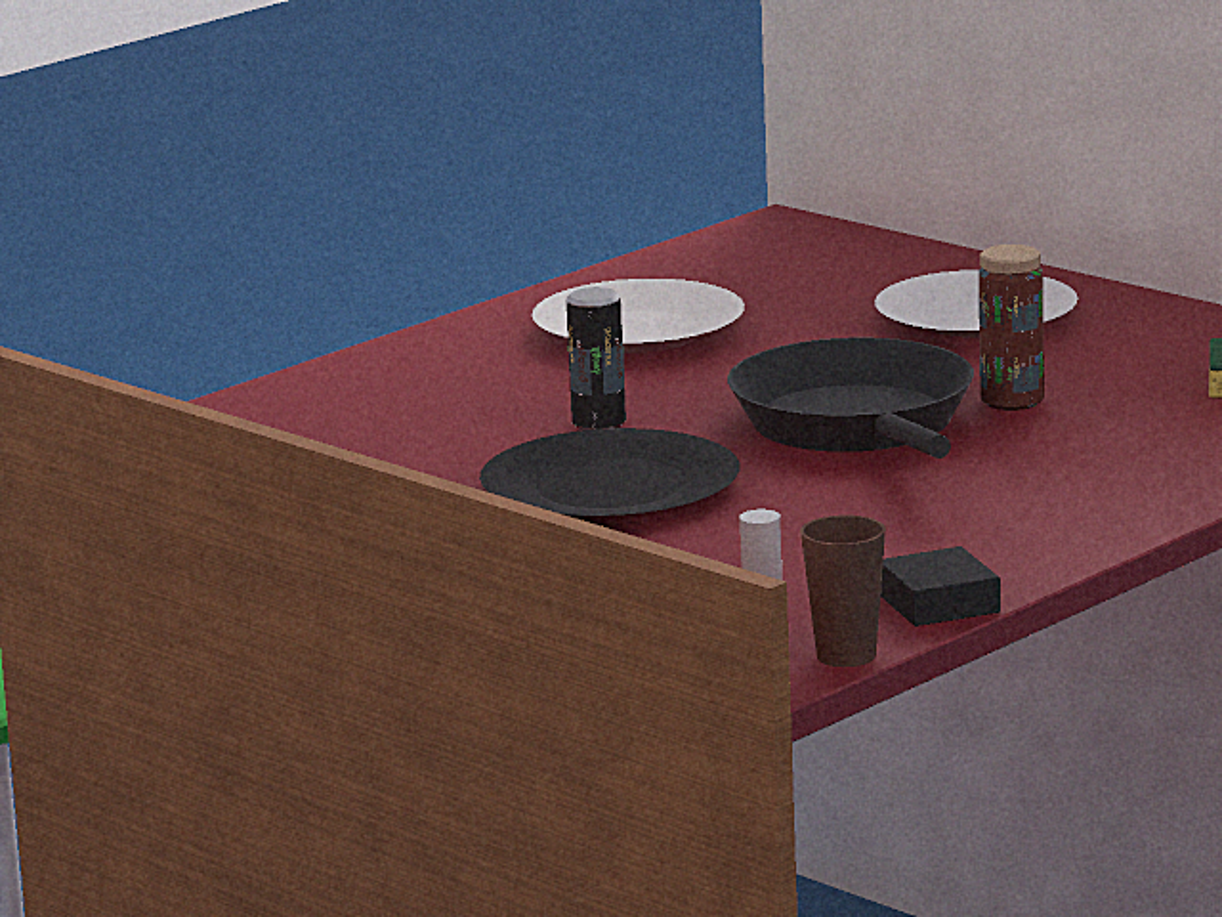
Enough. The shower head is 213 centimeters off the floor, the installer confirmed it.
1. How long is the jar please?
16 centimeters
